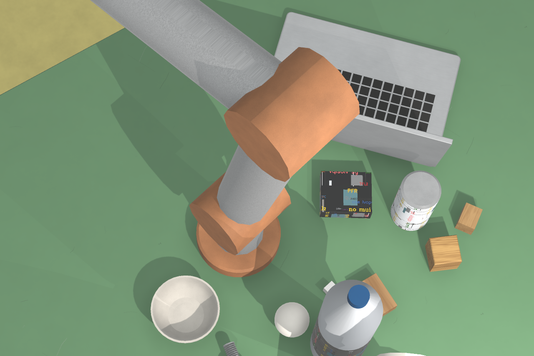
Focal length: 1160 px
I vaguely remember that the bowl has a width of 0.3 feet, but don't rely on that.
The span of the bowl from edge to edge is 0.4 feet.
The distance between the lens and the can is 6.1 feet.
